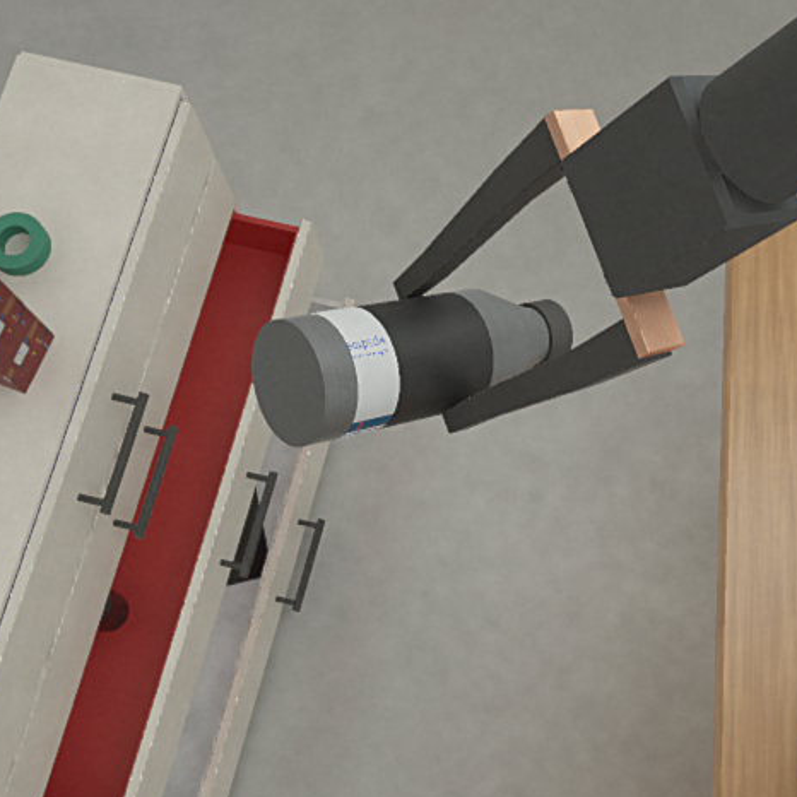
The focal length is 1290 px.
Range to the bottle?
49.6 cm
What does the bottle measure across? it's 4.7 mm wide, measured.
Roughly 4.7 cm. The 4.7 mm figure must have the wrong number or unit.
